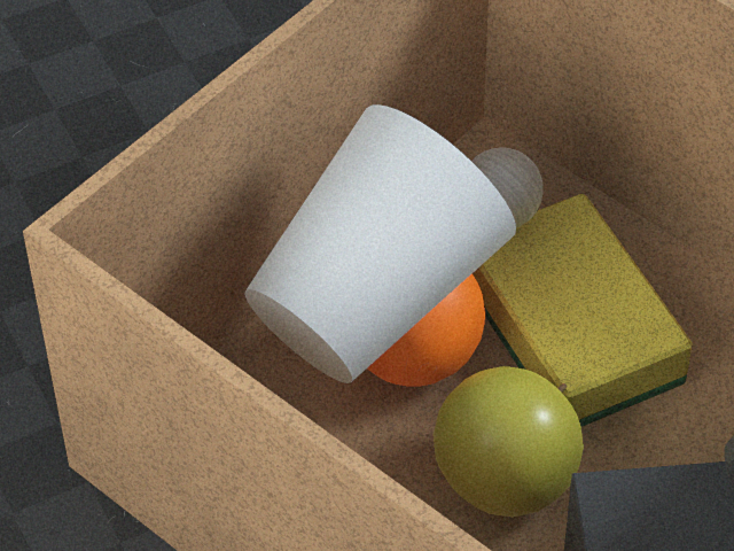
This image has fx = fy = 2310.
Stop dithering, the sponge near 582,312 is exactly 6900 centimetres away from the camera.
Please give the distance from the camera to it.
Roughly 108.4 centimetres. The 6900 centimetres figure must have the wrong number or unit.
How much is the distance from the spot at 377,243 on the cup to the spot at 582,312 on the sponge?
14.6 centimetres
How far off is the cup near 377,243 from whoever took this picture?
98 centimetres
